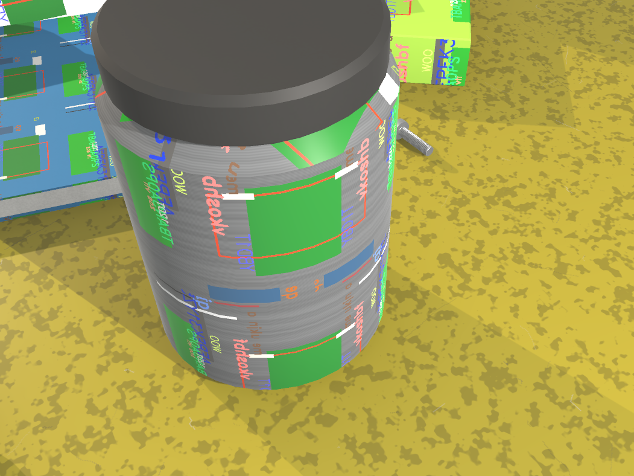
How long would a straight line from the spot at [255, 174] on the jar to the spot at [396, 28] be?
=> 21.2 cm.
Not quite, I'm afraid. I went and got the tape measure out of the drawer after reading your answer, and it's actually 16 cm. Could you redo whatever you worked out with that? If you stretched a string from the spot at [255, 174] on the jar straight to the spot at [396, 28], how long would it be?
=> 16 cm.
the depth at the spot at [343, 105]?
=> 13.1 cm.
